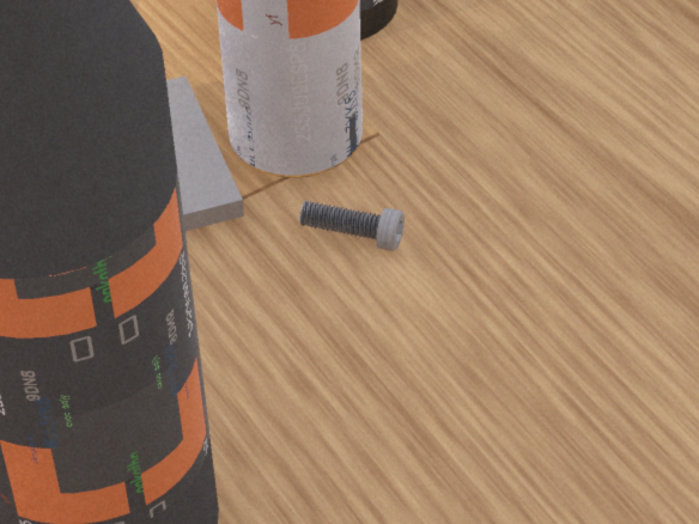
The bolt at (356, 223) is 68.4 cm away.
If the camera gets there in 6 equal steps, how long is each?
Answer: 11.4 cm.
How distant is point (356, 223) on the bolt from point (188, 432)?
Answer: 16 cm.
